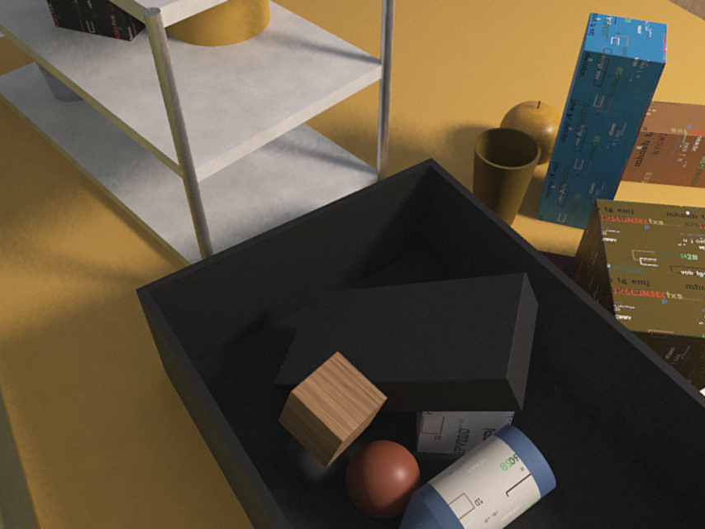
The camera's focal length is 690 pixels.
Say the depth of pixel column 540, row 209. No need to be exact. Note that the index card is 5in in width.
30in.
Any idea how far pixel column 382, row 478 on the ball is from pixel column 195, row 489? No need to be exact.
6in.
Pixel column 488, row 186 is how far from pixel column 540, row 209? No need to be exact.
3in.
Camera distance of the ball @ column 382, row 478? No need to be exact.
20in.
